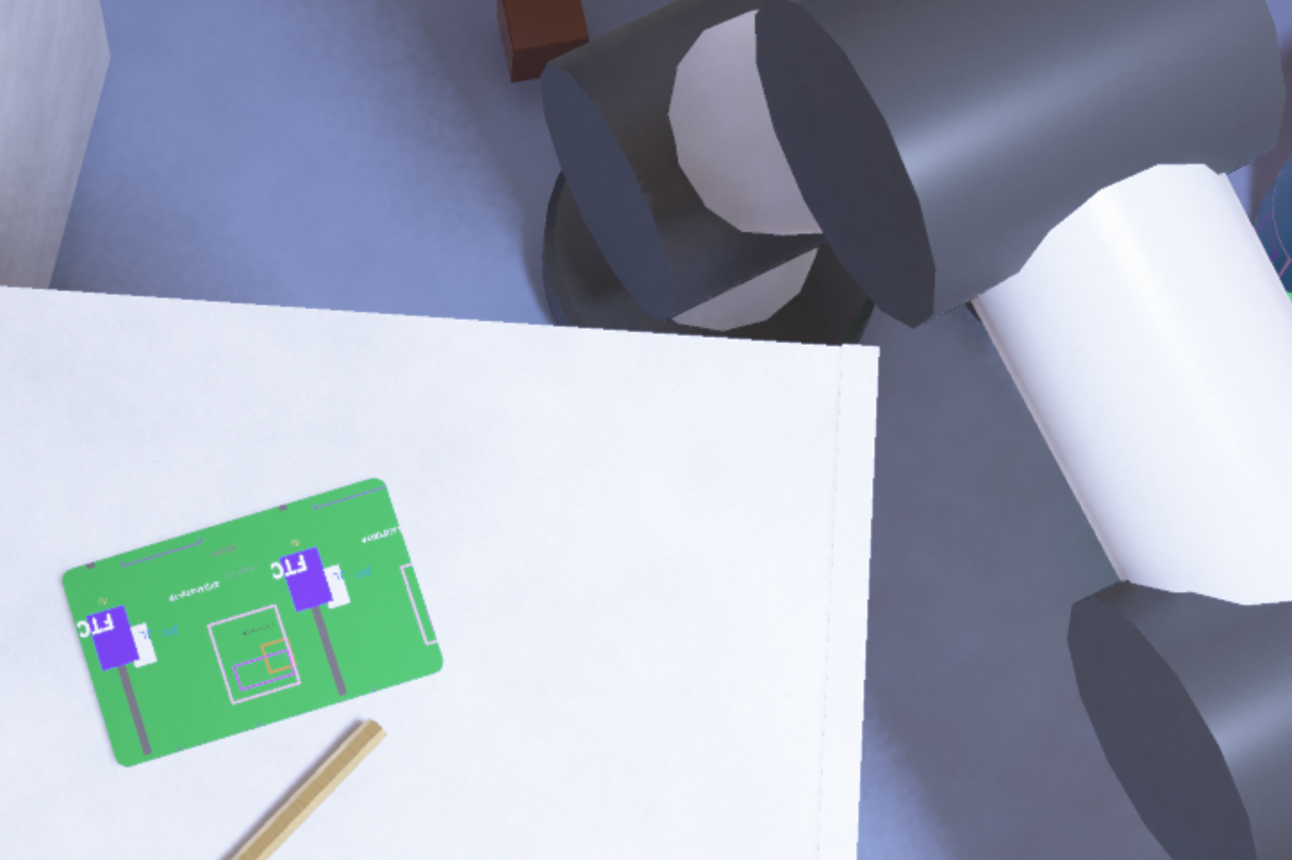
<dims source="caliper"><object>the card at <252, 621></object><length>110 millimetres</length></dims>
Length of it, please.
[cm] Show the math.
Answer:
Actual size: about 11.0 cm (your figure)
No estimate is needed, so the answer is 11.0 cm.
